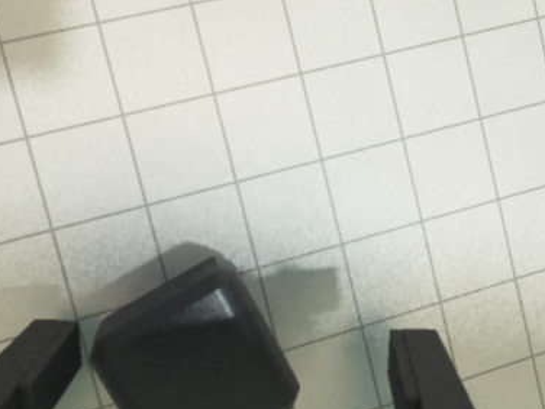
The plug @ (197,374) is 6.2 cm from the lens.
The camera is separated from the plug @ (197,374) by 6.2 cm.
